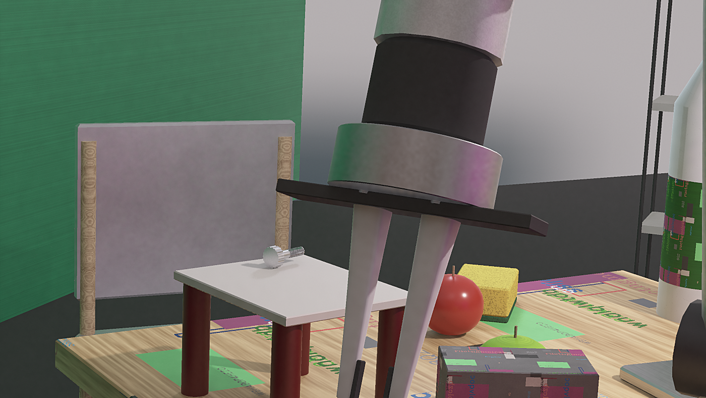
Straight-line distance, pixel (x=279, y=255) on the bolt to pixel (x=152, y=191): 139.9 cm.
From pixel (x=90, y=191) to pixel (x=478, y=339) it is 126.9 cm.
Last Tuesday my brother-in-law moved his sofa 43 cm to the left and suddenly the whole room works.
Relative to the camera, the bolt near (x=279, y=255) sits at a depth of 120.7 cm.
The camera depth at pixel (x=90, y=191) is 250.8 cm.
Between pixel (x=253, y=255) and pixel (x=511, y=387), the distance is 165 cm.
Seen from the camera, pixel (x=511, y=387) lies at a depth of 105.9 cm.
